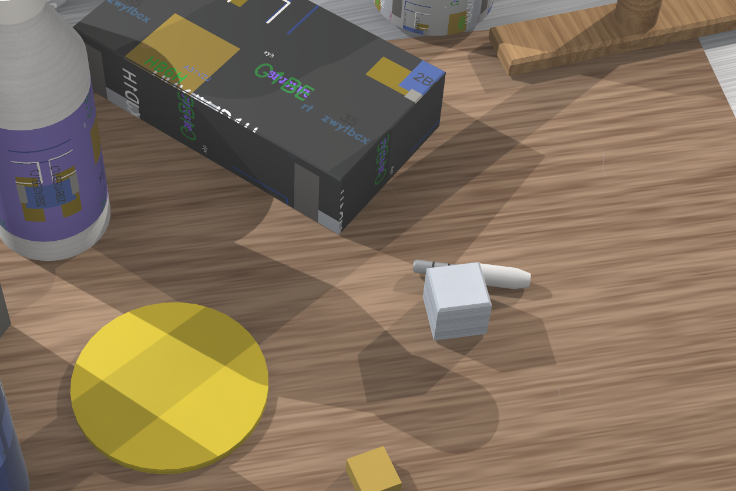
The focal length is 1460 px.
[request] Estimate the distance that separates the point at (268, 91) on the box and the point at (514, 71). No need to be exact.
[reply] 0.15 m
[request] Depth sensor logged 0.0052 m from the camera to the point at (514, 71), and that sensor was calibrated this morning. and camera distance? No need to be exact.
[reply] 0.0052 m can't be right. It looks like about 0.78 m.
